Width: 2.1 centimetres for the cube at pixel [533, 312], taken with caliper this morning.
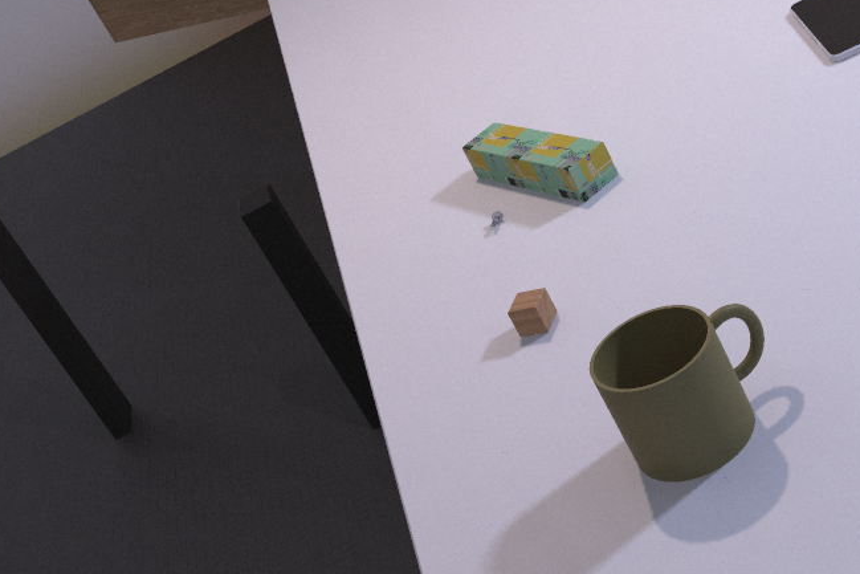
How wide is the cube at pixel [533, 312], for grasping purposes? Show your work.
Actual size = 2.1 cm (as stated)
There's nothing to calculate: the width is 2.1 cm.
